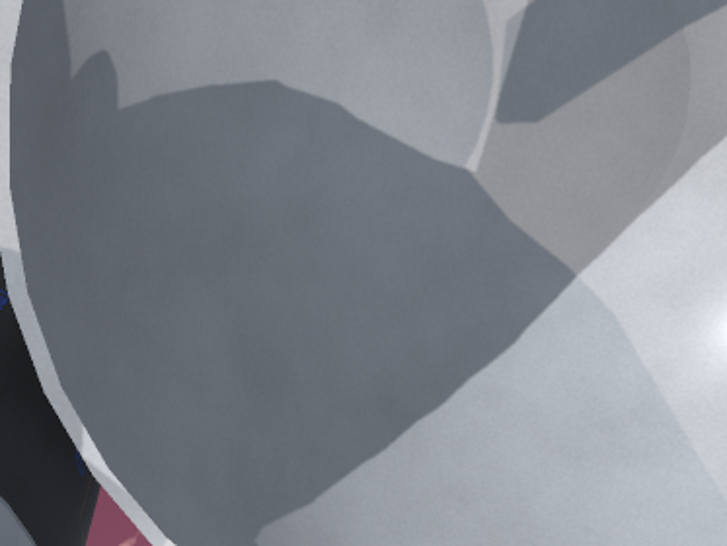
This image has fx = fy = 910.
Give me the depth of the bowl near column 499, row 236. 0.227 metres.
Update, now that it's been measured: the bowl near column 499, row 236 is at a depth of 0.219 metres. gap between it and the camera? 0.219 metres.
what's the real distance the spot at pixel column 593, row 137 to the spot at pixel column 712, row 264 0.04 metres.
